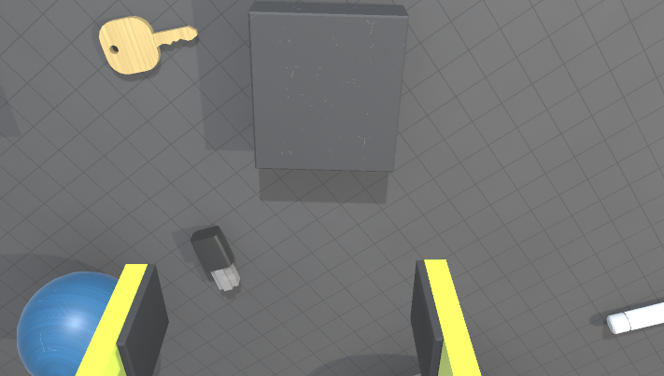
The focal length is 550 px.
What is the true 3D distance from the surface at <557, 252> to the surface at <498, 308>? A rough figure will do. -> 5 centimetres
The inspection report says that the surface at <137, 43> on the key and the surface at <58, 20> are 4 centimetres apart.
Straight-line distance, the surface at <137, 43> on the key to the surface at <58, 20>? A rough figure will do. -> 4 centimetres
